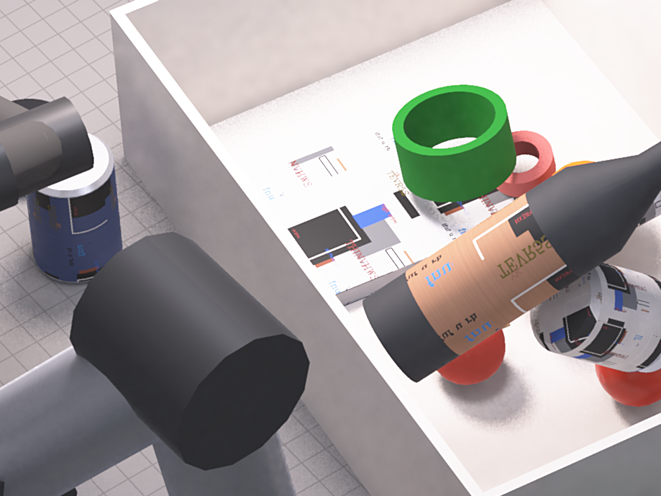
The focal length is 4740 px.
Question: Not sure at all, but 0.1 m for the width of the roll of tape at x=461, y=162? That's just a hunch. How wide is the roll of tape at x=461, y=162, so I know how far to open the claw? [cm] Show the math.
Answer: Depth ~ 383.4 cm
Edges: (397, 155), (511, 131)
Span in pixels = sqrt((511 - 397)**2 + (155 - 131)**2) = 116 px
Actual span = depth * span in pixels / focal length = 383.4 * 116 / 4740 = 9.4 cm
